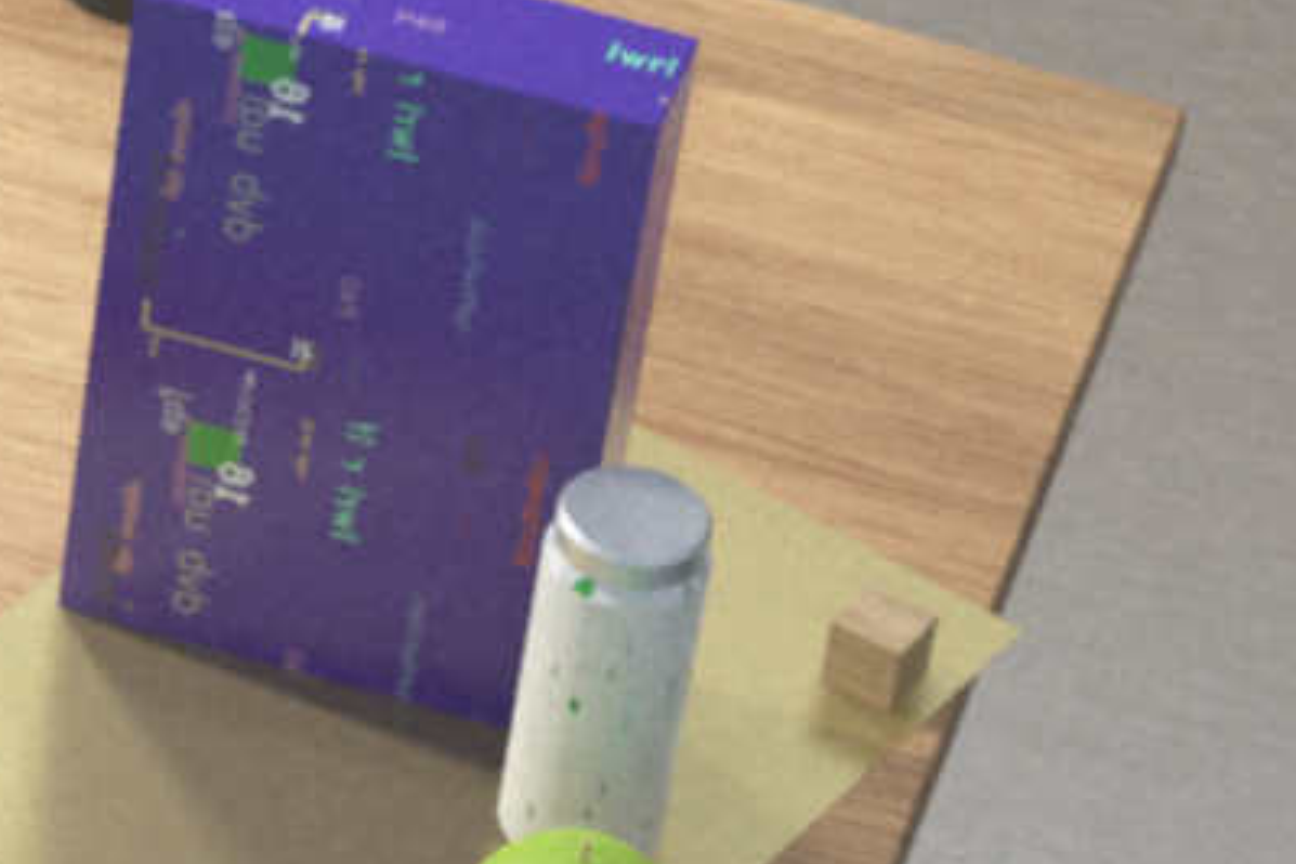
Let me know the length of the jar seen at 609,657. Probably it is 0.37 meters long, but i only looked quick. 0.13 meters
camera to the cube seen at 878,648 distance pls 3.23 meters
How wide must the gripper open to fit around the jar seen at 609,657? 0.06 meters
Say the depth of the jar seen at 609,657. 3.08 meters
